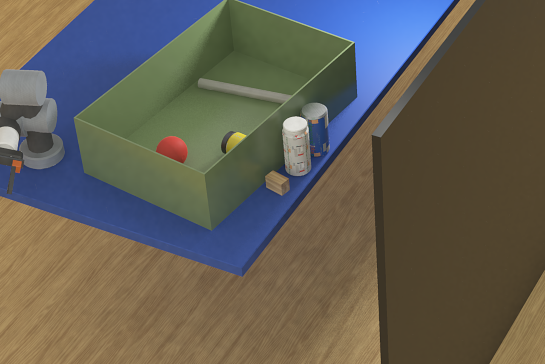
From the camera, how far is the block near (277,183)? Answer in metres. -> 3.68
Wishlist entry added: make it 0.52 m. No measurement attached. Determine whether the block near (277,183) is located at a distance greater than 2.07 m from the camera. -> Yep
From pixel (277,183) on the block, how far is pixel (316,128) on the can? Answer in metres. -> 0.17
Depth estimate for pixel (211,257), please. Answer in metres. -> 3.54
